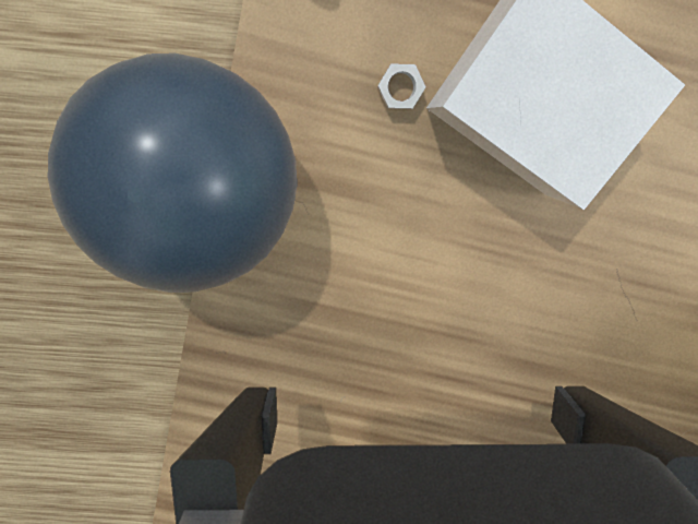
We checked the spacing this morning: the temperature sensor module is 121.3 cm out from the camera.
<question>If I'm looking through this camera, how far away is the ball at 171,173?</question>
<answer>approximately 10.6 cm</answer>
